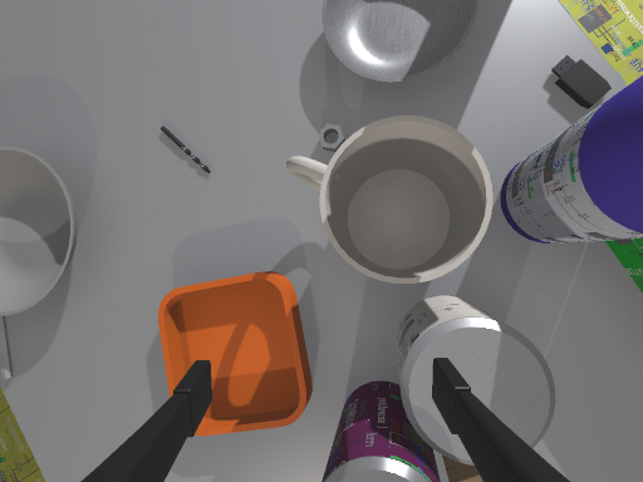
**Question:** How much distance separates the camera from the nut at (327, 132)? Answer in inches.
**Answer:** 12.2 inches.

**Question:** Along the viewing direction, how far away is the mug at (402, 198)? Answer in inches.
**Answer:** 11.8 inches.

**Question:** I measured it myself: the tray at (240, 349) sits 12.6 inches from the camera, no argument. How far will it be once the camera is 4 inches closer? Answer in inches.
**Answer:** 8.6 inches.

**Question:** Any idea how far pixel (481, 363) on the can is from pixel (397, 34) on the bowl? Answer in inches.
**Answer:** 10.2 inches.

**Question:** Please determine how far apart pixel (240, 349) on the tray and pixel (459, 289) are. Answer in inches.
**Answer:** 7.3 inches.

